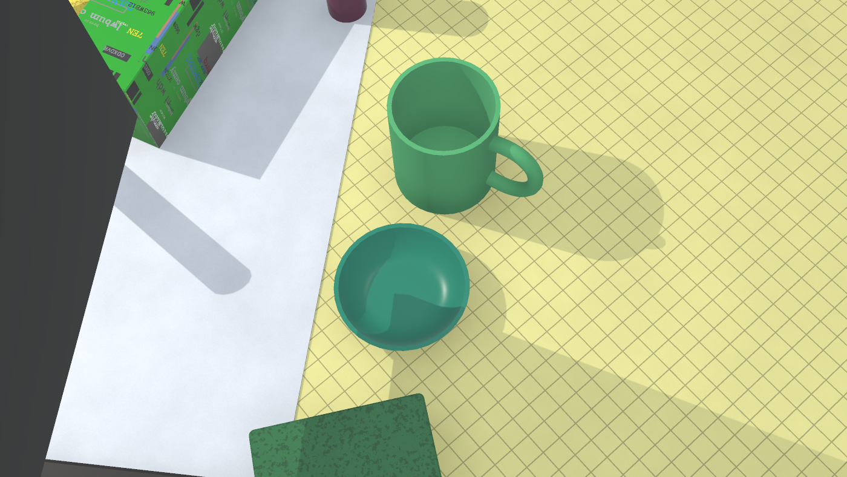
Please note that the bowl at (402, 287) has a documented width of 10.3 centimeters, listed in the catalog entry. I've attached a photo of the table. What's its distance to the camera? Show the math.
Actual size ~ 10.3 cm, as given
Edge pixels: (341, 317), (462, 256)
Size in pixels = sqrt((462 - 341)**2 + (317 - 256)**2) = 136 px
Focal length ~ 940 px
Depth = focal length * actual size / size in pixels = 940 * 10.3 / 136 = 71.2 cm
